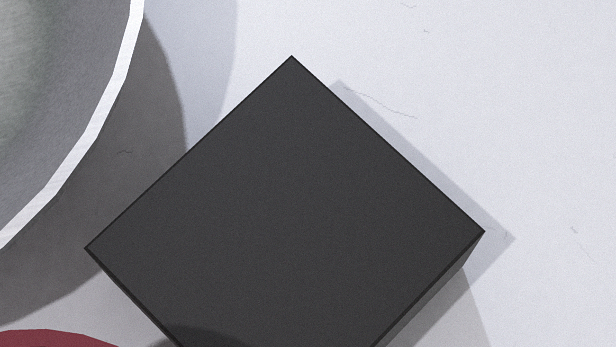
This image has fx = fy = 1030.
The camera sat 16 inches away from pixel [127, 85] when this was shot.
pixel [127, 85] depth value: 16 inches
